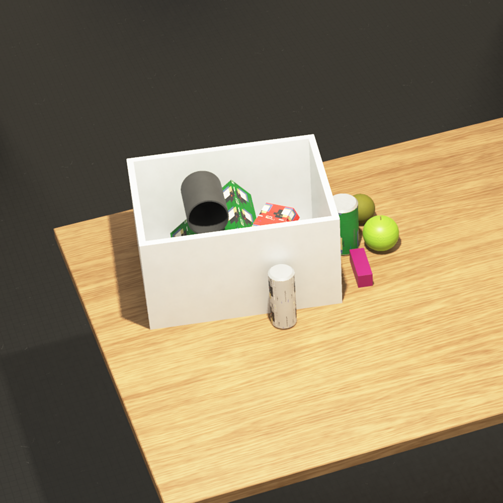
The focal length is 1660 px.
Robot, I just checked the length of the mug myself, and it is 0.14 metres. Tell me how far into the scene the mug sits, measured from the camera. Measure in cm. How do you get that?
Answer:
Physical size: about 14.0 cm, as given
Edge pixels: (197, 171), (211, 232)
Size in the image = sqrt((211 - 197)^2 + (232 - 171)^2) = 63 px
Distance from the camera = focal length * physical size / size in the image = 1660 * 14.0 / 63 = 368.9 cm
